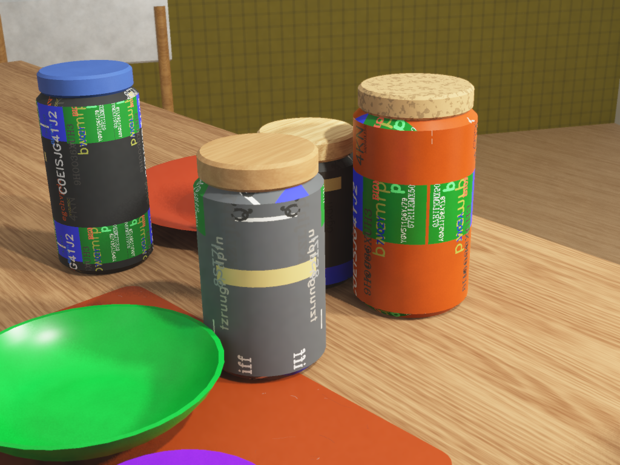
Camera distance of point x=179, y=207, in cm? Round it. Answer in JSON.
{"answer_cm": 75}
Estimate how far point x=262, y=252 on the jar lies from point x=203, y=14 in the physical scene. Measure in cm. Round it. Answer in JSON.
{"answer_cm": 315}
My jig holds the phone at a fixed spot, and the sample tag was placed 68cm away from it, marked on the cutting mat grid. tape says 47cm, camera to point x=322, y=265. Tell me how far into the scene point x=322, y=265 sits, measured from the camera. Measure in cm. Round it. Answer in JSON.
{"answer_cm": 47}
